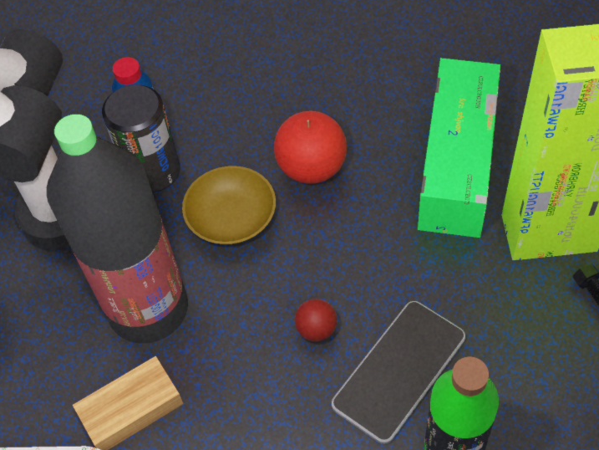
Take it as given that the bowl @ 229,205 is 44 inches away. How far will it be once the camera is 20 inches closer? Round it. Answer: 24 inches
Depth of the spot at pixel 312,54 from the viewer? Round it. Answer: about 49 inches
